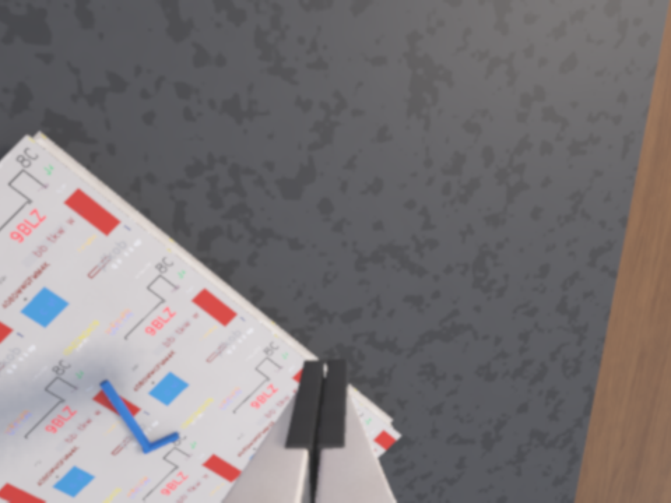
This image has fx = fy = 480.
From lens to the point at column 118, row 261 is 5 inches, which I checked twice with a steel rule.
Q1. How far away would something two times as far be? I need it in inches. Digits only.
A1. 10

